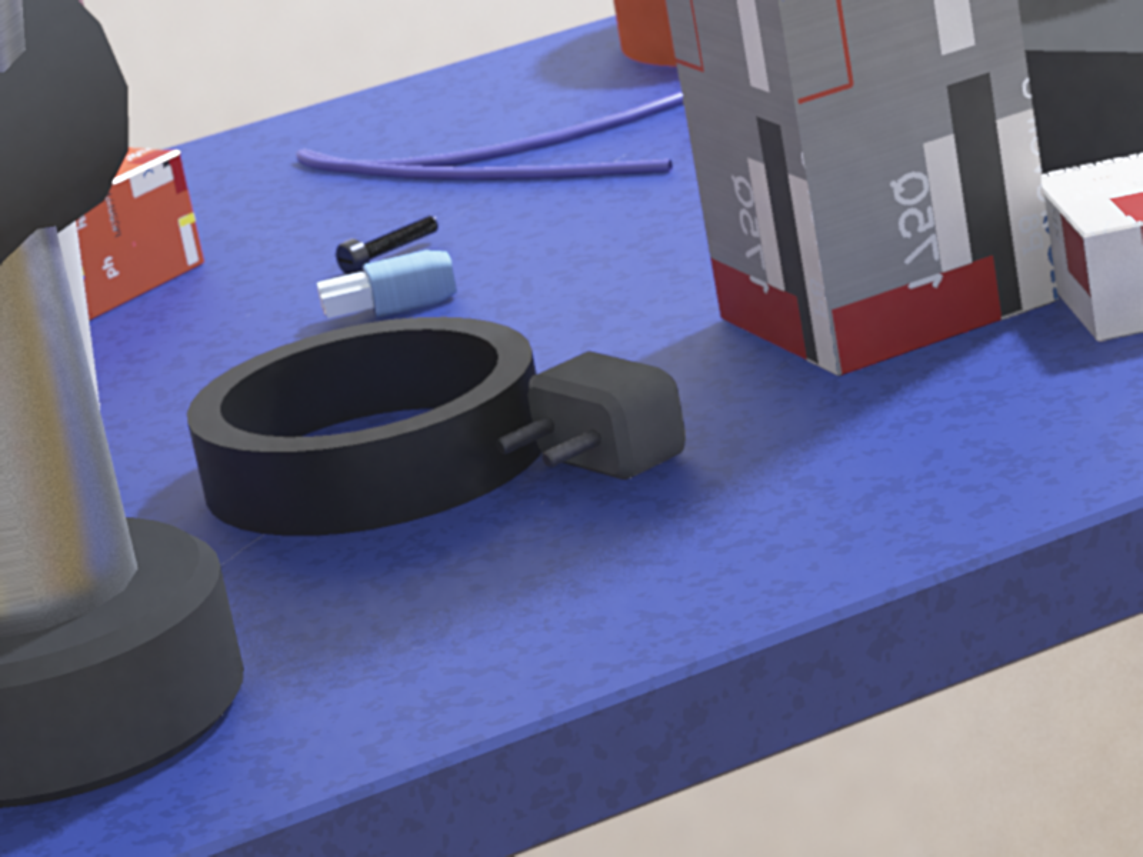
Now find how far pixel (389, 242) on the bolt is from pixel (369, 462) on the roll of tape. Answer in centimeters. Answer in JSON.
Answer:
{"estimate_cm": 22.2}
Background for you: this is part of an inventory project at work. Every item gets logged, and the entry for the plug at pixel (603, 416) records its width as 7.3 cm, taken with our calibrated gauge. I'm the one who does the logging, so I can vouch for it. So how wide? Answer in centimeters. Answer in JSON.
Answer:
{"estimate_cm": 7.3}
